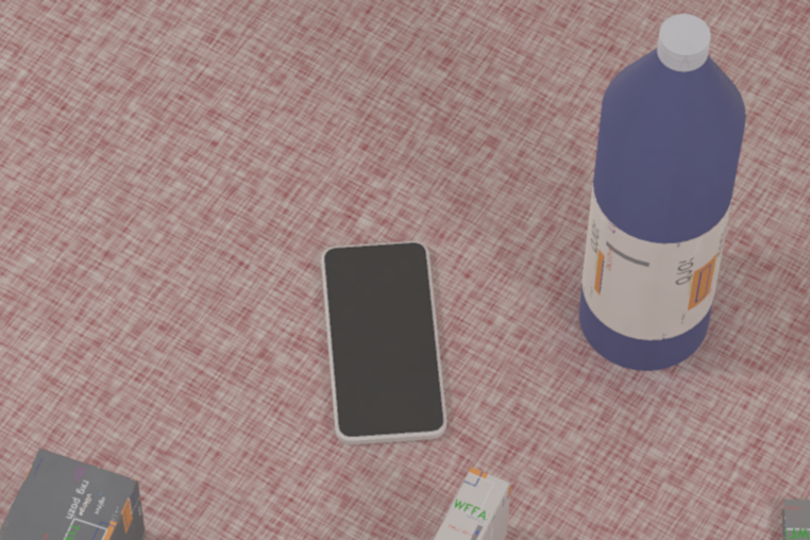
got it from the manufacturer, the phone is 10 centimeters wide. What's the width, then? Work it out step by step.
Real size = 10.0 cm, as given
No estimate is needed, so the answer is 10.0 cm.
